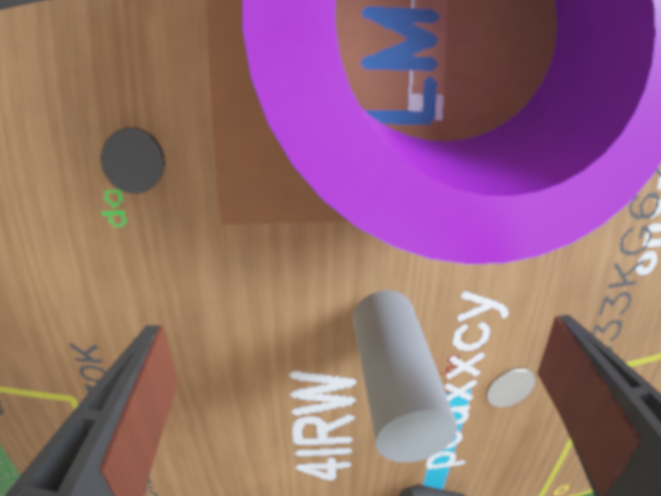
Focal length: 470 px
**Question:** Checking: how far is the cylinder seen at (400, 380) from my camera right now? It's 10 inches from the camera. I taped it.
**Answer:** 10 inches.

